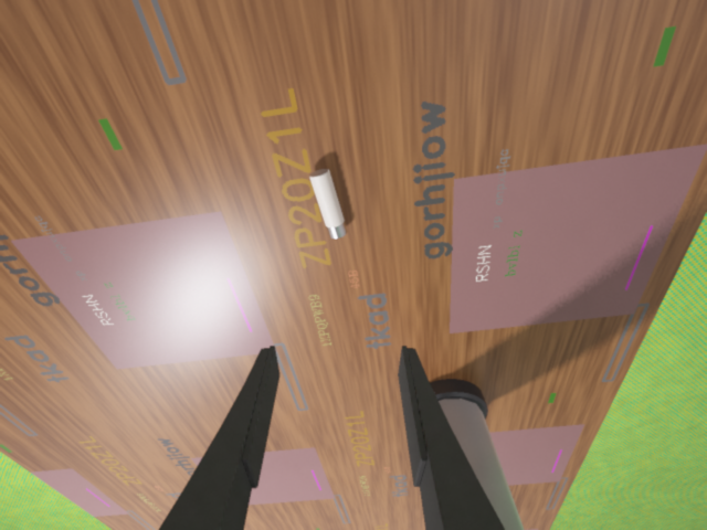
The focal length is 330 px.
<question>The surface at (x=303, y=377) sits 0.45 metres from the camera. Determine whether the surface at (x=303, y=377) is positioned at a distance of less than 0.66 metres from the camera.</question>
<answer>yes</answer>
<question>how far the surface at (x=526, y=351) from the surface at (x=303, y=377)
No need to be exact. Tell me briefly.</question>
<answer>0.29 metres</answer>
